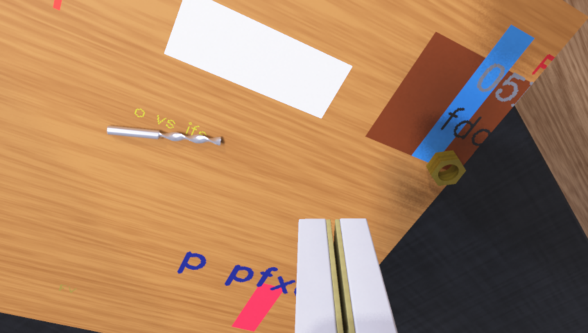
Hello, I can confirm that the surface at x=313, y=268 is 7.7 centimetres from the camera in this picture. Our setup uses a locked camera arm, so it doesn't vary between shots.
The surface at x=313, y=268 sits 7.7 centimetres from the camera.
